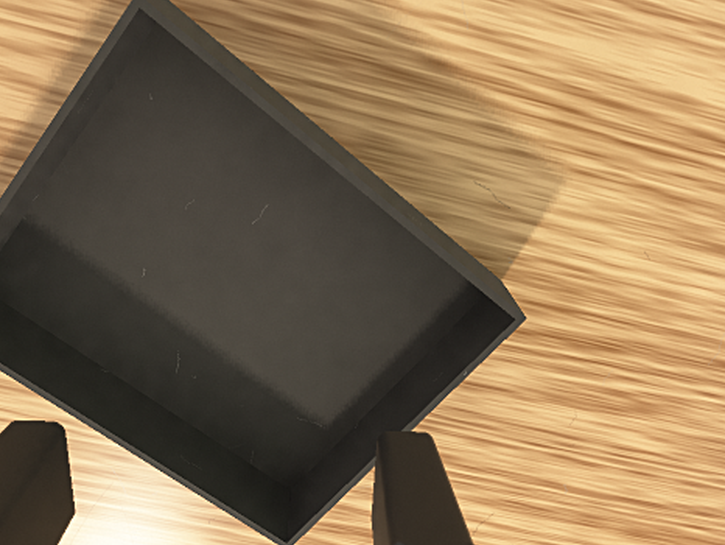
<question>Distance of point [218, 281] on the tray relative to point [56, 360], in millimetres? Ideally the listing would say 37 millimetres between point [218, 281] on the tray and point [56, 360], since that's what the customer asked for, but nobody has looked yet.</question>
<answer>roughly 51 millimetres</answer>
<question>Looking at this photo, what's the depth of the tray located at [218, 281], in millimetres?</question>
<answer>186 millimetres.</answer>
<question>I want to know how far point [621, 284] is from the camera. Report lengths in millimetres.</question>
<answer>Somewhere near 196 millimetres.</answer>
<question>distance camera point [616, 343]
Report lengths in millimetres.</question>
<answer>203 millimetres.</answer>
